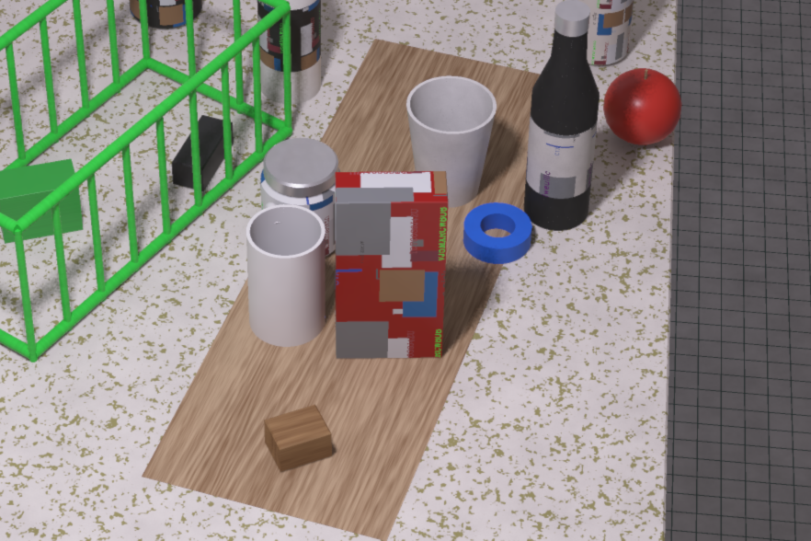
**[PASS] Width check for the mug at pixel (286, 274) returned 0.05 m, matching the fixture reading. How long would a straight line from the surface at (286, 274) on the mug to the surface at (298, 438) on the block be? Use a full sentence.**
Taking depth into account, the surface at (286, 274) on the mug and the surface at (298, 438) on the block are 0.11 m apart.

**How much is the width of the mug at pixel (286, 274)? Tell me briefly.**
Edge to edge, the mug at pixel (286, 274) spans 0.05 m.

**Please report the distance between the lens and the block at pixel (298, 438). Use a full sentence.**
The distance between the lens and the block at pixel (298, 438) is 1.49 m.

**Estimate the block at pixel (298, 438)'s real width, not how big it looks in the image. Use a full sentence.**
The width across the block at pixel (298, 438) works out to 0.04 m.

